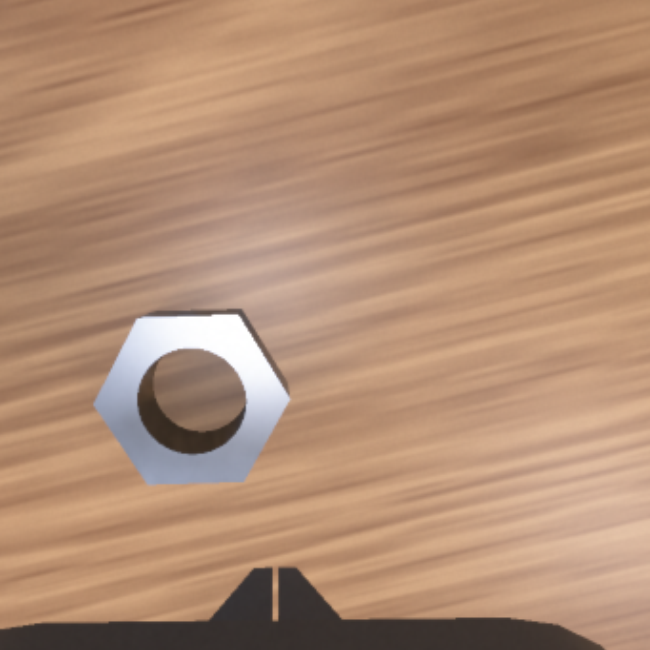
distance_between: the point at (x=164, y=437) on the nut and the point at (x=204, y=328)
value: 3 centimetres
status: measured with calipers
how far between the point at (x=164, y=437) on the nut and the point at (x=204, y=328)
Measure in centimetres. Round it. 3 centimetres
